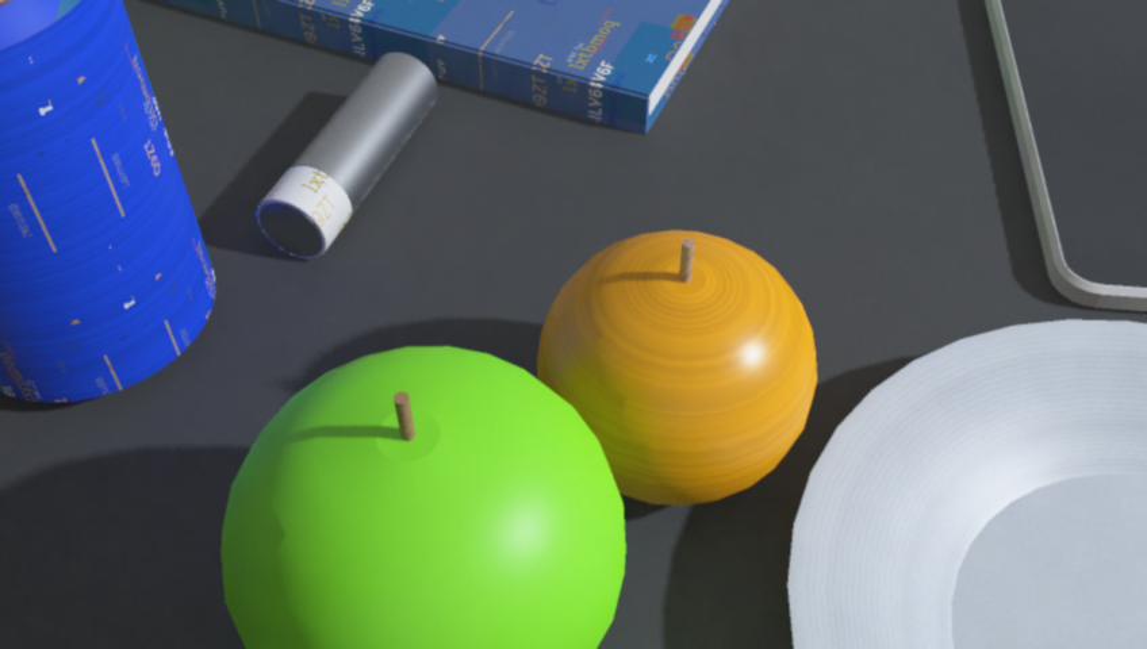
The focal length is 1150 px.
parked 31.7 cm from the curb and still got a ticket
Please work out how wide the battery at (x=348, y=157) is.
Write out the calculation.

Distance ≈ 31.9 cm
Opposite edges: (321, 131), (377, 177)
Span in pixels = √((377 - 321)² + (177 - 131)²) = 72 px
Actual span = distance × span in pixels / focal length = 31.9 × 72 / 1150 = 2.0 cm
